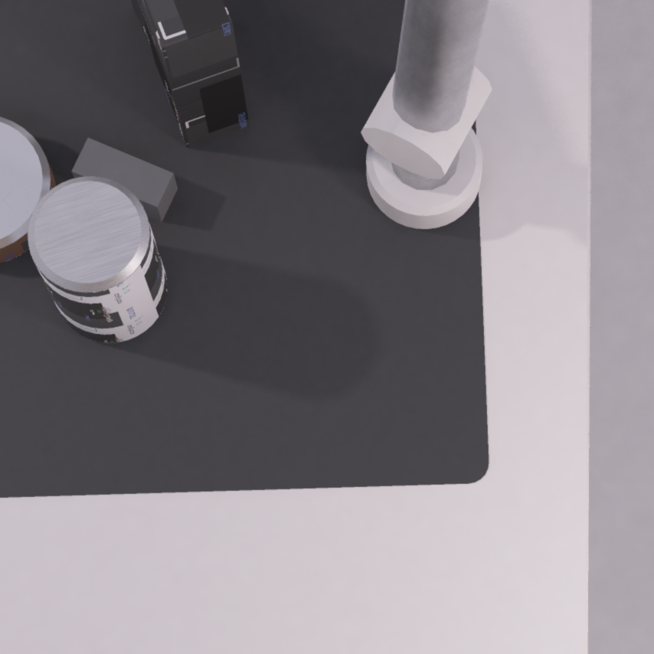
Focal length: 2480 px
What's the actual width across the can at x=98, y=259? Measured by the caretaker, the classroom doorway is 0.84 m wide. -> 0.06 m
